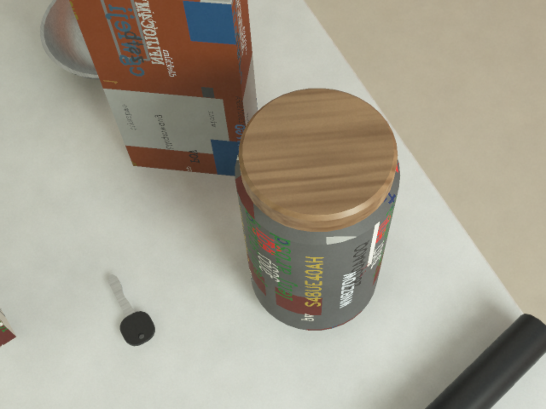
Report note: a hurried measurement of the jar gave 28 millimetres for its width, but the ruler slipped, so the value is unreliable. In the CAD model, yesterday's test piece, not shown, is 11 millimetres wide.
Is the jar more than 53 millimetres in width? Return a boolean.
true

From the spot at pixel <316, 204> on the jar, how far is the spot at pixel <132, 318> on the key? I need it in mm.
185 millimetres

